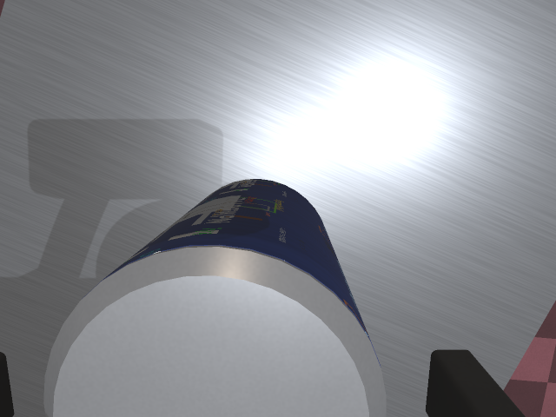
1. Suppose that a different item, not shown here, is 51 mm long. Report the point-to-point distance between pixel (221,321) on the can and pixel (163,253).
16 mm
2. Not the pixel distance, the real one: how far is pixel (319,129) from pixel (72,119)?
110 mm
